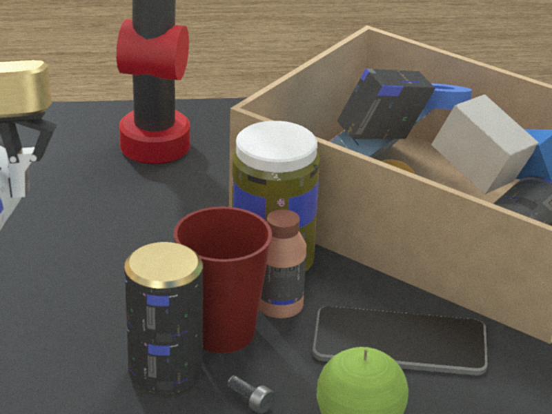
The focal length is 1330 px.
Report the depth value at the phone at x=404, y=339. 122.9 centimetres
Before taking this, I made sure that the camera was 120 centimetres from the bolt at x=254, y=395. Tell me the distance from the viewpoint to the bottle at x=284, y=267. 129.9 centimetres
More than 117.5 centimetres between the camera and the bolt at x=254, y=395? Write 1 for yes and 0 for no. 1
